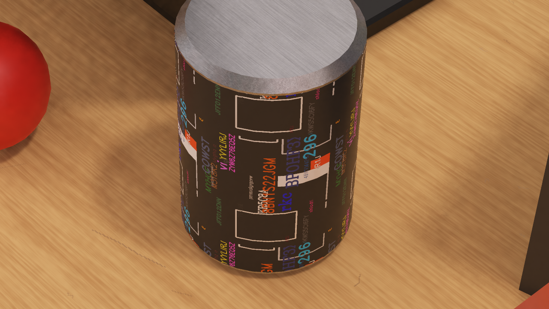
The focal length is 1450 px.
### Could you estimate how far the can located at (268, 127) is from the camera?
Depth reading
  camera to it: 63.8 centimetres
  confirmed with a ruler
63.8 centimetres

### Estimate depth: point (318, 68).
62.9 centimetres

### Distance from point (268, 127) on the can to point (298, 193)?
4.7 centimetres

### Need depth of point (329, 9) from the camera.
65.7 centimetres

